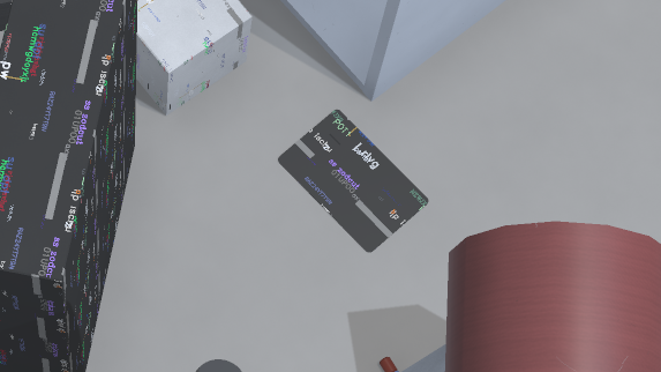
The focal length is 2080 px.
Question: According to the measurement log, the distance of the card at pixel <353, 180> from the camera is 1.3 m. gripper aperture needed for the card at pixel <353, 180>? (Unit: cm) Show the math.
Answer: Depth ≈ 130.0 cm (from the question)
Edges: (325, 208), (381, 152)
Size in the image = √((381 - 325)² + (208 - 152)²) = 79 px
Real size = depth × size in the image / focal length = 130.0 × 79 / 2080 = 4.9 cm
